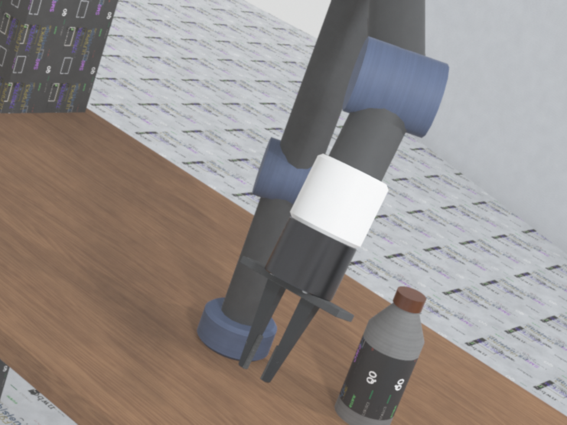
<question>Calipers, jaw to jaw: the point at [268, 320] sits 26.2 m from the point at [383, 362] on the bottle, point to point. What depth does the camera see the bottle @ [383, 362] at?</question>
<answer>121.7cm</answer>
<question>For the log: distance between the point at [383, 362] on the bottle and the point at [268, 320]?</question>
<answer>Roughly 26.2cm. The 26.2 m figure must have the wrong number or unit.</answer>
